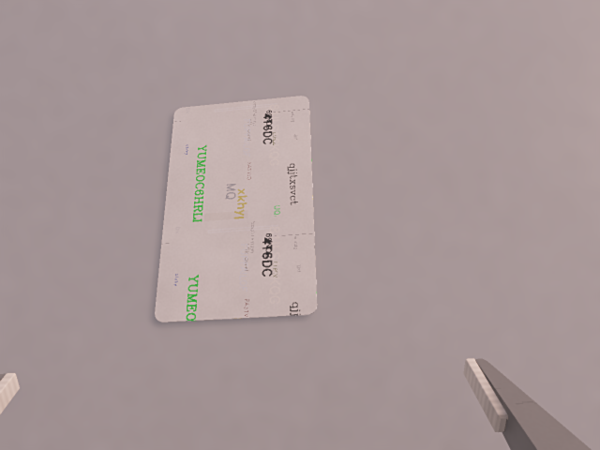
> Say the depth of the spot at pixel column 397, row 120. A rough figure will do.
7 inches
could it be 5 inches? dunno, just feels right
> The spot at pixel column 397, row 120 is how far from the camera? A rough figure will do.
7 inches
